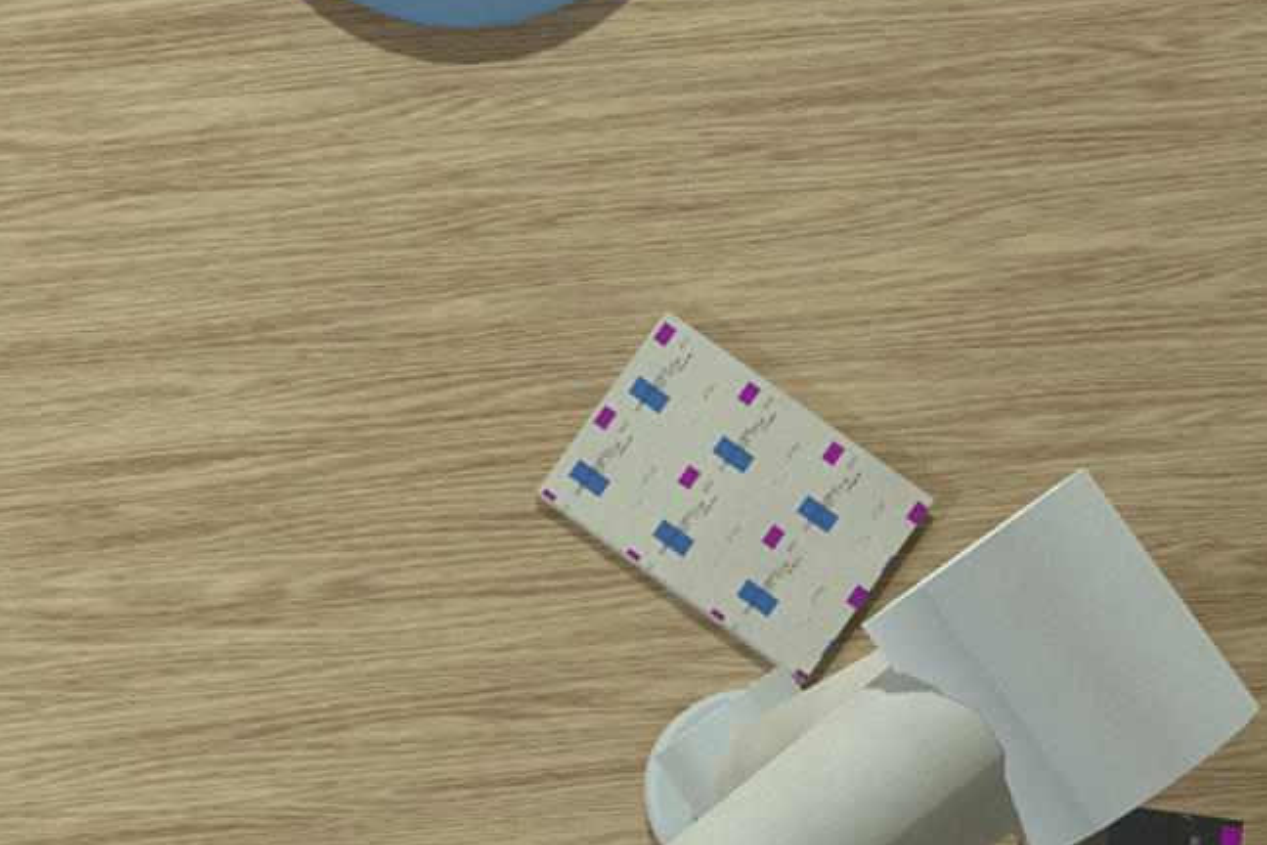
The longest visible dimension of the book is 0.18 m.
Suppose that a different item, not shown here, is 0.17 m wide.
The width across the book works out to 0.12 m.
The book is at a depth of 1.46 m.
